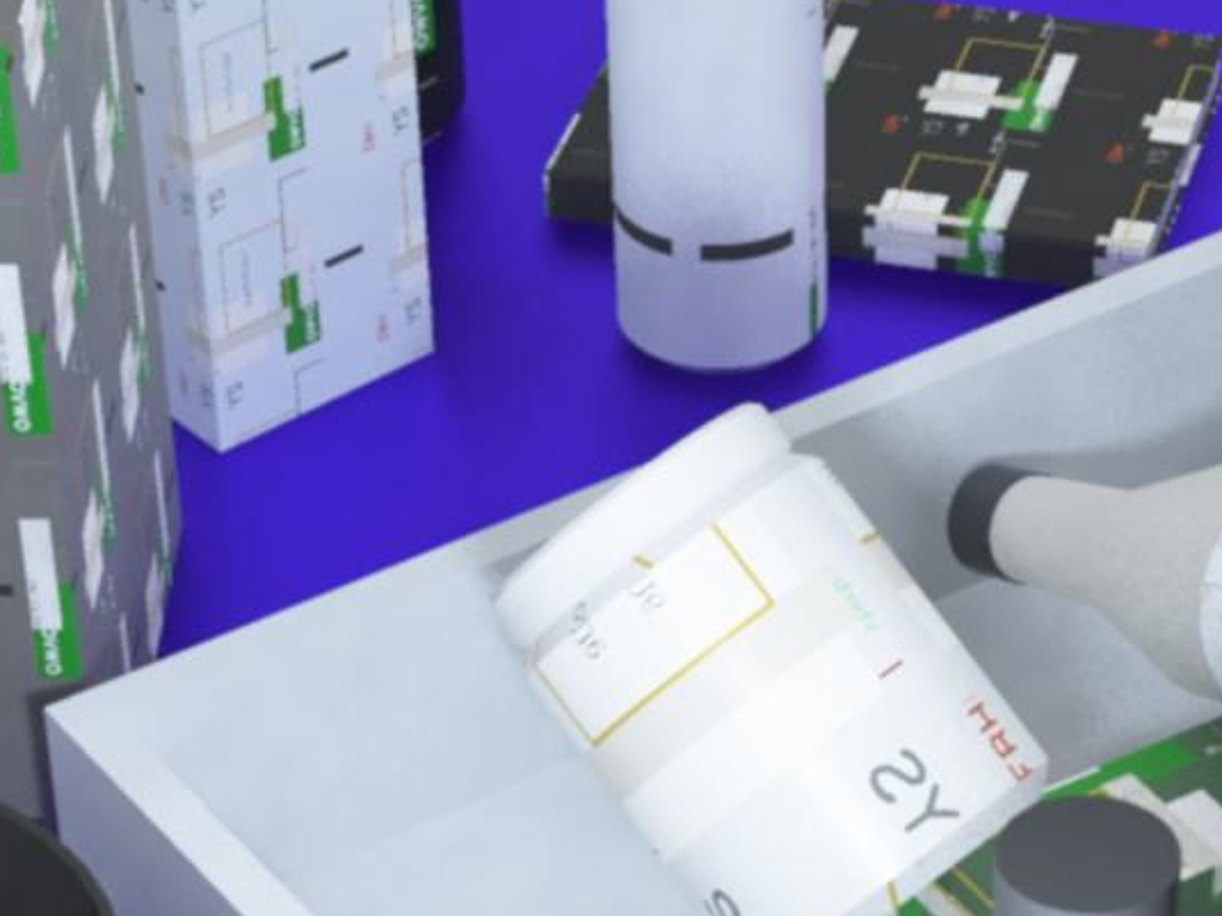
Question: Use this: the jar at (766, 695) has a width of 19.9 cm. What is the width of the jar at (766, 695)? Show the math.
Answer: True size ≈ 19.9 cm (given)
There's nothing to calculate: the width is 19.9 cm.
